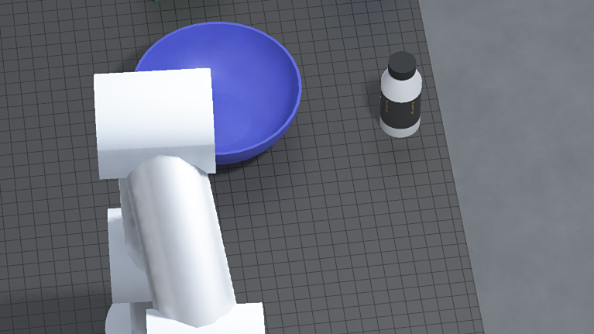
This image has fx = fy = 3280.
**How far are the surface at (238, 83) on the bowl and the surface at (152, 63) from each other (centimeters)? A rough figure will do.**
10cm

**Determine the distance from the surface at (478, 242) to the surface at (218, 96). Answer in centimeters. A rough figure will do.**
75cm

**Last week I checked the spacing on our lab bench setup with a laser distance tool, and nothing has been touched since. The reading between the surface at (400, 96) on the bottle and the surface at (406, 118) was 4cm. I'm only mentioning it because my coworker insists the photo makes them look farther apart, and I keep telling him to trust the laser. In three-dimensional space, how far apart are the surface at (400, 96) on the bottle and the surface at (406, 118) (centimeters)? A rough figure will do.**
4cm

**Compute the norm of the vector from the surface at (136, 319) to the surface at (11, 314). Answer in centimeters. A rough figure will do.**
17cm

